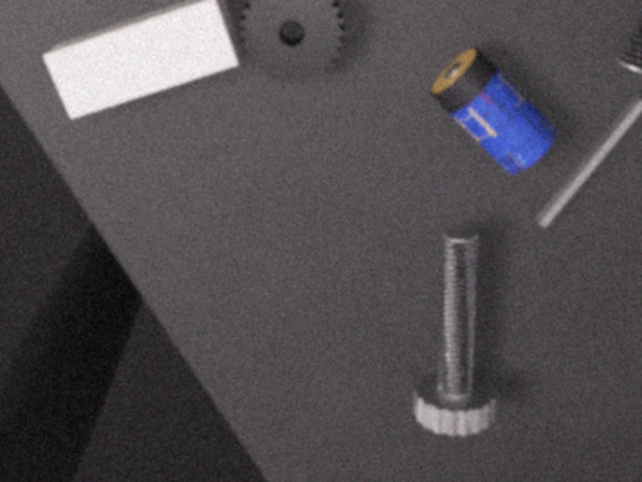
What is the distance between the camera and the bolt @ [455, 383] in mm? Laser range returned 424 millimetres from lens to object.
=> 424 millimetres
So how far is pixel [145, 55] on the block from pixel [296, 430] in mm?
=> 206 millimetres
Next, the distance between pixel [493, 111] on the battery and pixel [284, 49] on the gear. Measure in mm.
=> 89 millimetres
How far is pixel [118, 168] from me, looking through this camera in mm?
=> 410 millimetres
